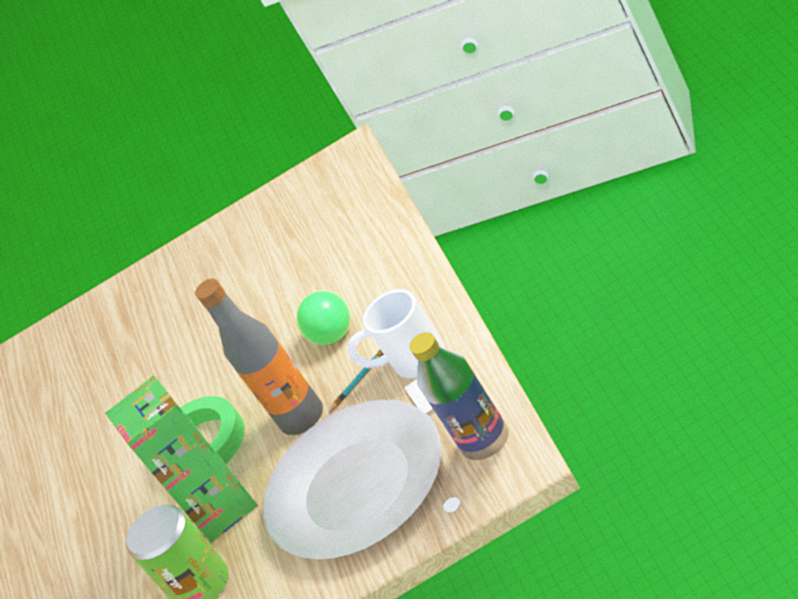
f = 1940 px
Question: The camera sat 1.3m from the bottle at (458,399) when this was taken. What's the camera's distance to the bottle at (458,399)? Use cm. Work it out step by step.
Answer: Distance from the camera ≈ 130.0 cm (given)
No estimate is needed, so the answer is 130.0 cm.
